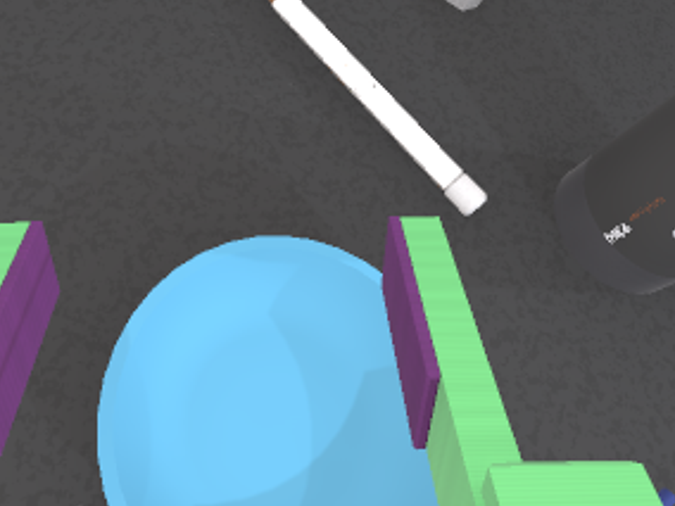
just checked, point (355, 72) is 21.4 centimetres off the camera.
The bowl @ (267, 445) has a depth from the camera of 16.9 centimetres.
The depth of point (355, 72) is 21.4 centimetres.
